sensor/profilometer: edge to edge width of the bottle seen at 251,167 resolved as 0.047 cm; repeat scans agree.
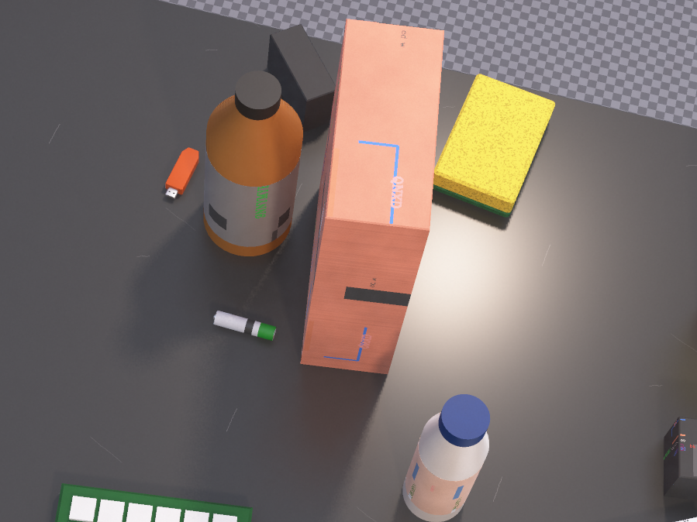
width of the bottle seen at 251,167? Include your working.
0.047 cm can't be right, so I'll go by the picture.
Depth ≈ 112.3 cm
Endpoints: (205, 160), (298, 166)
Size in pixels = √((298 − 205)² + (166 − 160)²) = 93 px
Focal length ≈ 1660 px
True size = depth × size in pixels ÷ focal length = 112.3 × 93 ÷ 1660 = 6.3 cm
